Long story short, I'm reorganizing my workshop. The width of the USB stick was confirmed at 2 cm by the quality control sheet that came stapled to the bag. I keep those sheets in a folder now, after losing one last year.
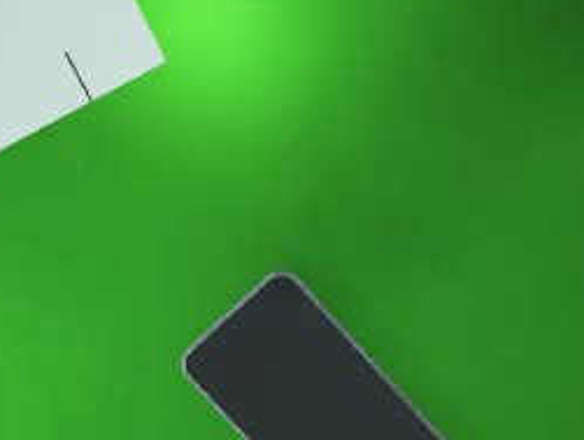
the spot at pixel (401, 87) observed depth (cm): 28
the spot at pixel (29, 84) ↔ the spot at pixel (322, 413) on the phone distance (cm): 20
